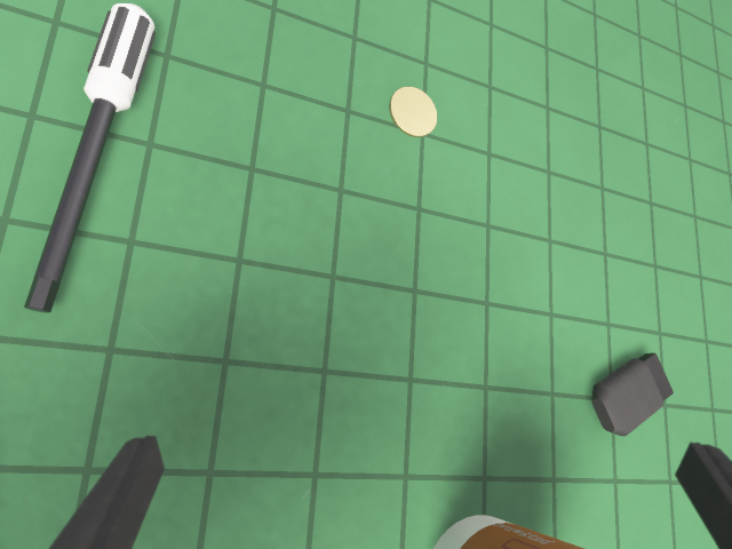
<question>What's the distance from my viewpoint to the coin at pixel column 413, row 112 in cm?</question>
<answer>approx. 24.7 cm</answer>
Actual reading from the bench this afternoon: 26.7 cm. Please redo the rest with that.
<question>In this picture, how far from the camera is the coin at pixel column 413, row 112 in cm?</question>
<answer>26.7 cm</answer>
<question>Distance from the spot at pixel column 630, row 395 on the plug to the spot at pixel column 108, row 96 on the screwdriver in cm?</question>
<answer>approx. 28.1 cm</answer>
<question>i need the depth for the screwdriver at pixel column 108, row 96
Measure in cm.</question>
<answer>approx. 19.5 cm</answer>
